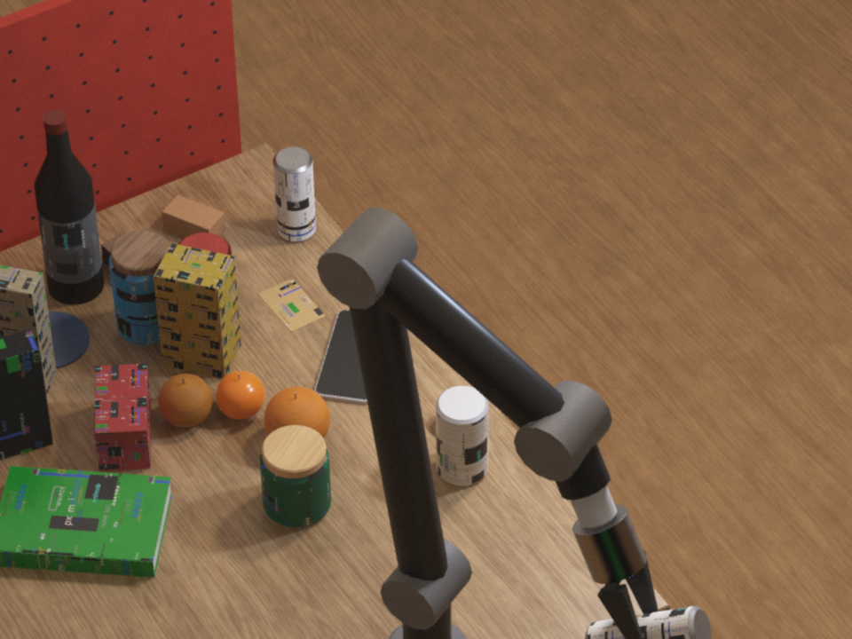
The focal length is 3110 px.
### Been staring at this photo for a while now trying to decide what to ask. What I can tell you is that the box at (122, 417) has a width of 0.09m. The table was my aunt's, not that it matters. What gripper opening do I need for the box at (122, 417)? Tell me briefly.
That's given as 0.09m.

